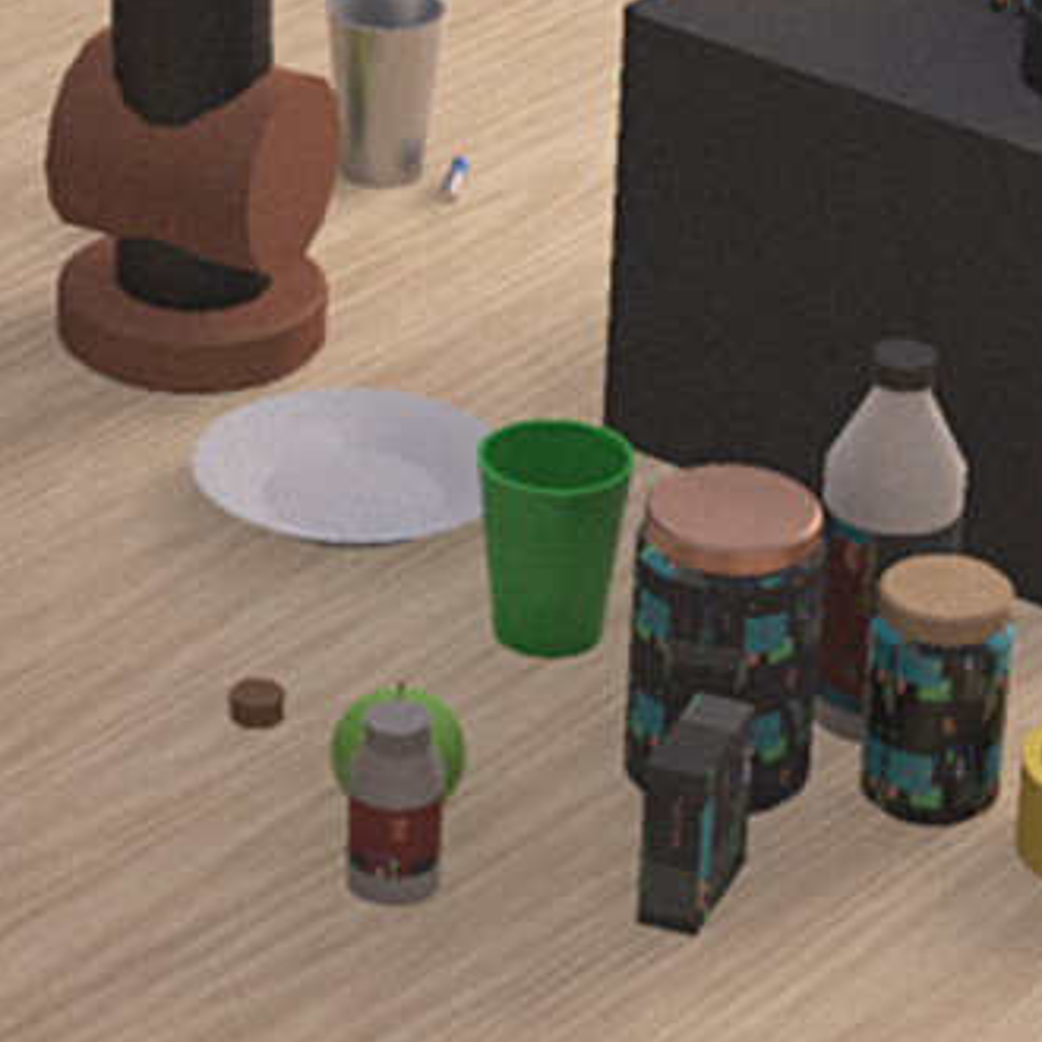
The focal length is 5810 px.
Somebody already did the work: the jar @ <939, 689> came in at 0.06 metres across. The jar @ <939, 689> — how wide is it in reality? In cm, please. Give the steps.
True size = 6.0 cm (your figure)
No estimate is needed, so the answer is 6.0 cm.
